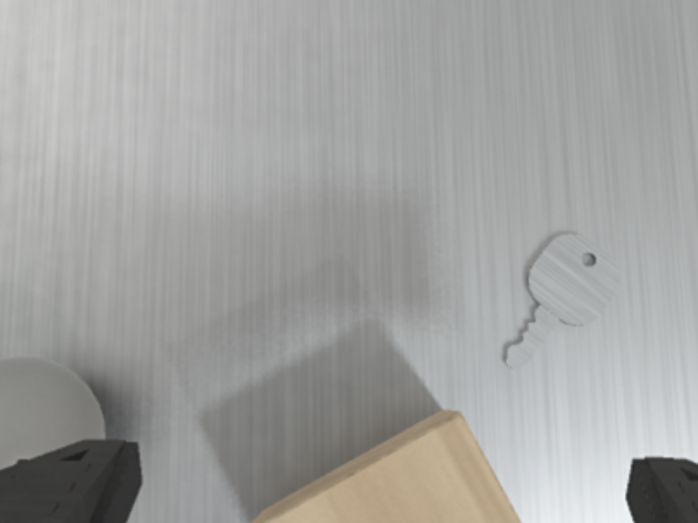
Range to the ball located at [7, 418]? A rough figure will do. 0.2 m.
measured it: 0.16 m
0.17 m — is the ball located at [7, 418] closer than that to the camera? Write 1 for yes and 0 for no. 1
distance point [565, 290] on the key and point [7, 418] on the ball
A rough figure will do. 0.11 m.
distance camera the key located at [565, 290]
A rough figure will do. 0.19 m.
